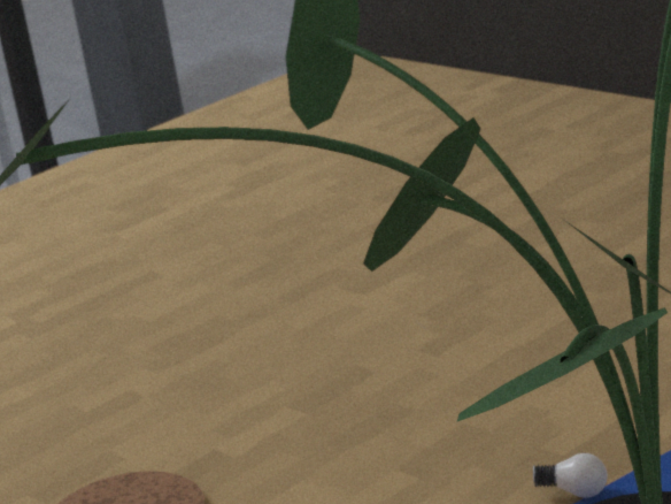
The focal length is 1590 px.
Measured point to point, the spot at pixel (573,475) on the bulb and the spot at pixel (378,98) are 71 cm apart.
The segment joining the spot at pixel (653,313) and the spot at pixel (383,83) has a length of 101 cm.
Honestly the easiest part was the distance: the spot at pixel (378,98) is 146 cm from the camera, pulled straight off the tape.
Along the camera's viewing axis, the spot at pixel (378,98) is 146 cm out.
